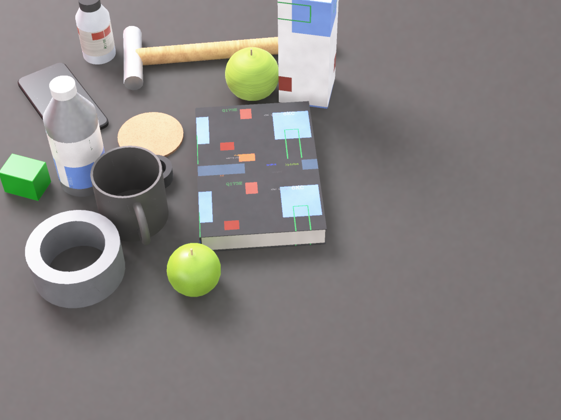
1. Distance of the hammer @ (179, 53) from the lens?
55.2 inches
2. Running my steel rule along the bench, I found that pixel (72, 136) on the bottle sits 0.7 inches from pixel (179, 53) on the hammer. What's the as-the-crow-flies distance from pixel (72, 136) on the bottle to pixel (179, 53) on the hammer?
I think there's been a mix-up: it looks like 11.3 inches, not 0.7 inches.
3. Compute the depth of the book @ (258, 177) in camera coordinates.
48.6 inches
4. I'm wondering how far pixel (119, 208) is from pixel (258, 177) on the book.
7.2 inches
